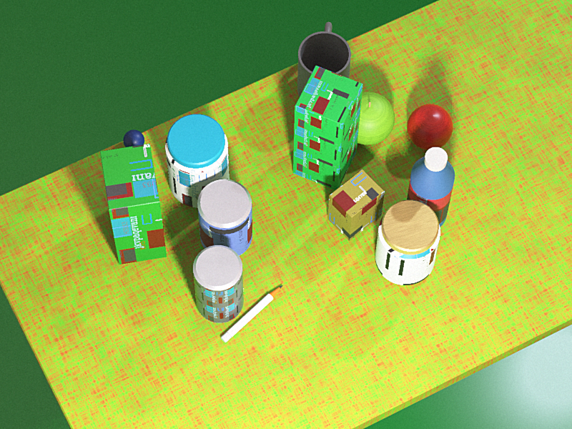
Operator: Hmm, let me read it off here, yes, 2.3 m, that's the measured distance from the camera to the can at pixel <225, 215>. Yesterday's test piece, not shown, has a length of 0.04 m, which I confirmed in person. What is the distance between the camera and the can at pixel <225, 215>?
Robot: 2.3 m
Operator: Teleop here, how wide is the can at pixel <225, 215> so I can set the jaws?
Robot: 0.07 m
